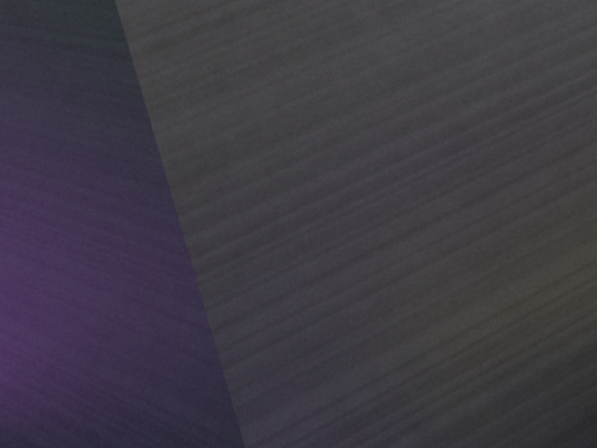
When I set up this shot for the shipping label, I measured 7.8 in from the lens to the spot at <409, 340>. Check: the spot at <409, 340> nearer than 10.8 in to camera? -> yes
